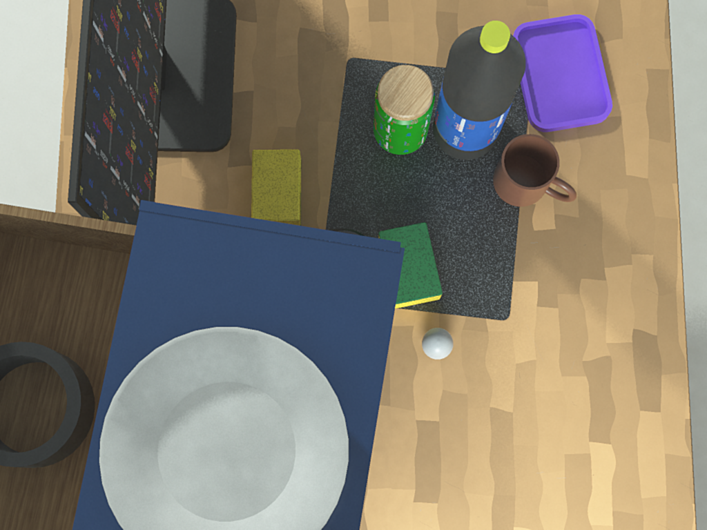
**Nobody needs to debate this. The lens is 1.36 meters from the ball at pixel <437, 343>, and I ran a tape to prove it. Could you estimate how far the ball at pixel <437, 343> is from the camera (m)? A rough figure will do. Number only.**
1.36

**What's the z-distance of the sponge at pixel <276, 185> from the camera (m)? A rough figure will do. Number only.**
1.4

